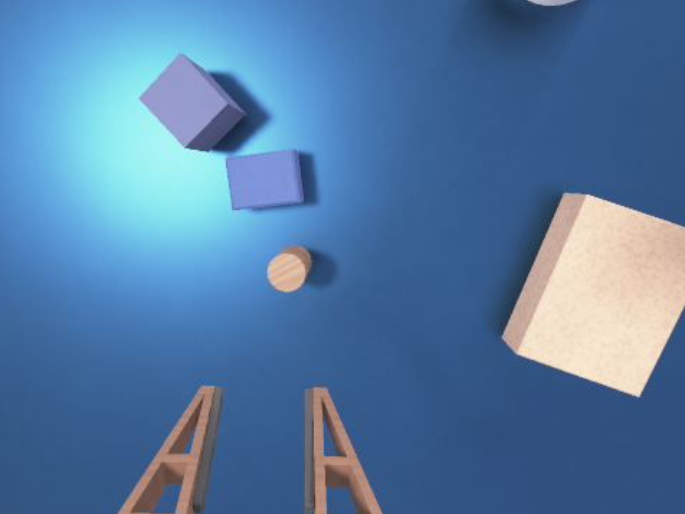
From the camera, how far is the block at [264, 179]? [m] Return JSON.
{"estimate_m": 0.285}
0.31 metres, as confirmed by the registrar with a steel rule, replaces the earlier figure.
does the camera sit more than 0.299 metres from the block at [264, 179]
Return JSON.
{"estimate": true}
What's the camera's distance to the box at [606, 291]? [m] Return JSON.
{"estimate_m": 0.306}
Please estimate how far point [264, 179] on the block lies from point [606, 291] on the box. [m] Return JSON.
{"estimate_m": 0.199}
